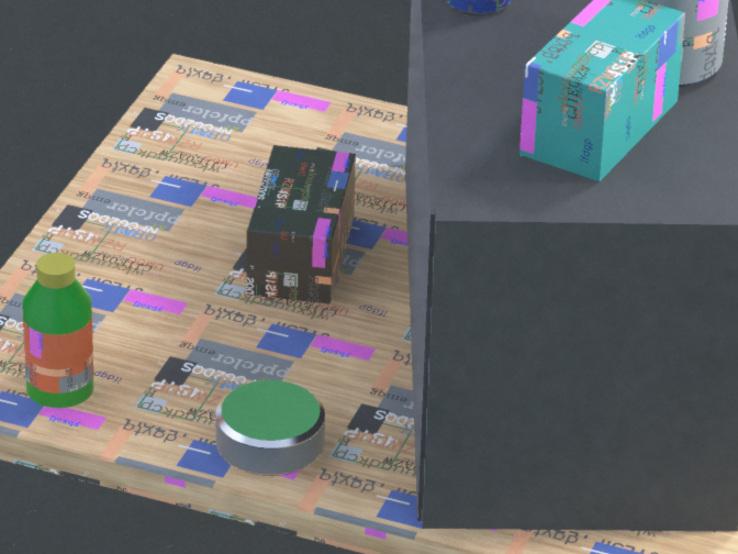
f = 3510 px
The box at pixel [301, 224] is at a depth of 2.88 m.
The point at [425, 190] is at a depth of 2.61 m.
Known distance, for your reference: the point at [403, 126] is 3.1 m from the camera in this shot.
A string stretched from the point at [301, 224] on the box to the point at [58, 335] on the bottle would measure 0.25 m.
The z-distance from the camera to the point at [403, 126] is 3.1 m.
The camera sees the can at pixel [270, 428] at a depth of 2.69 m.
